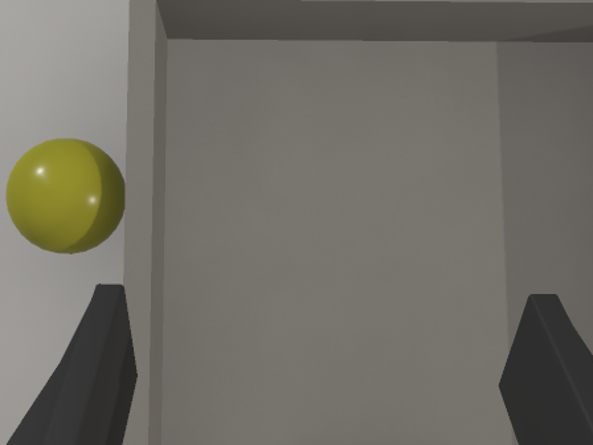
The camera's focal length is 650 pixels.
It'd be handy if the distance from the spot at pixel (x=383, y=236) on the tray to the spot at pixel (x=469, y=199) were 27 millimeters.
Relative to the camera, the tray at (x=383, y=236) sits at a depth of 212 millimeters.
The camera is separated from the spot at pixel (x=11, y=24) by 212 millimeters.
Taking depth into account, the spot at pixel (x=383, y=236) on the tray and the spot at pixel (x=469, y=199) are 31 millimeters apart.
